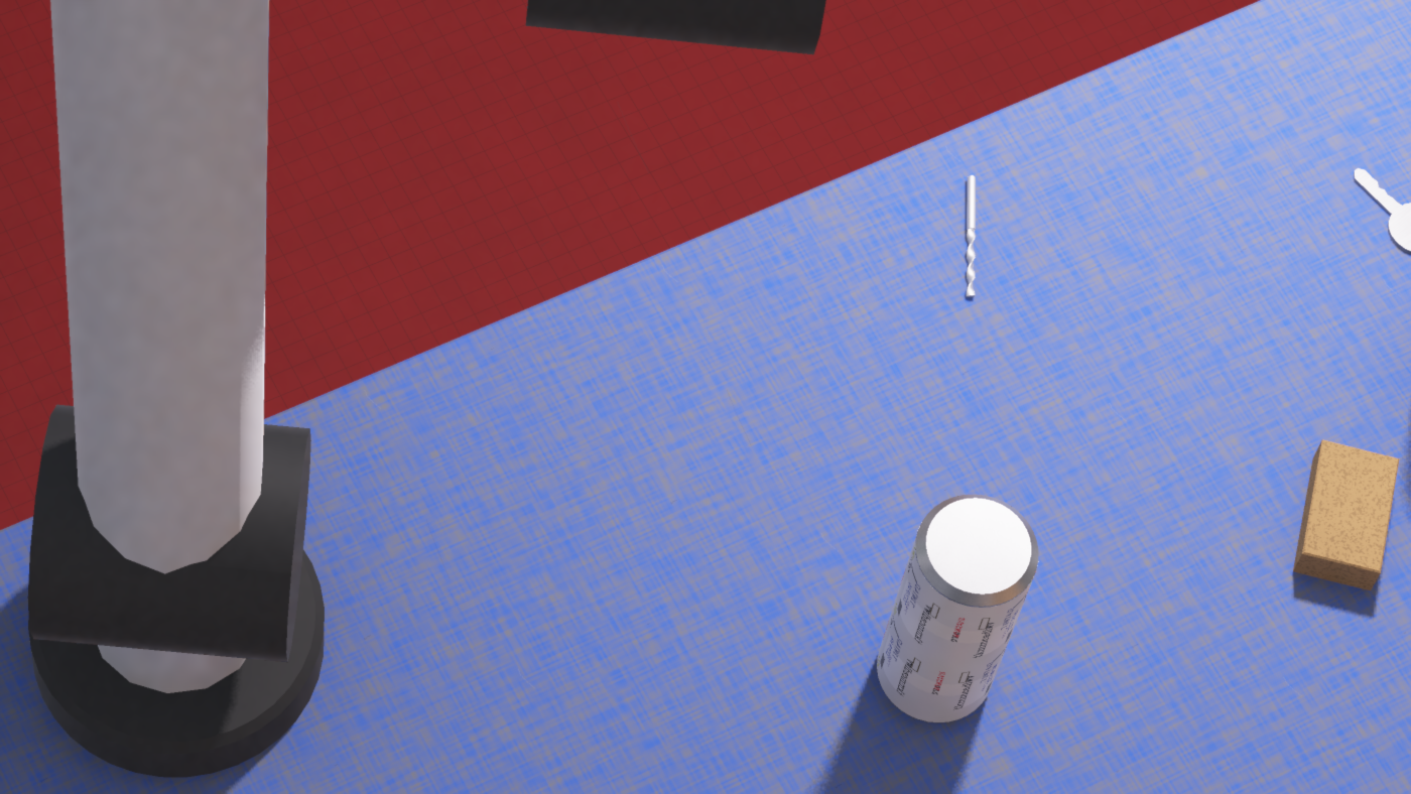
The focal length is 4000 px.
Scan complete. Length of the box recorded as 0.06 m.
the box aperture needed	0.04 m.
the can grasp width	0.05 m.
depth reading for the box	1.71 m.
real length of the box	0.06 m.
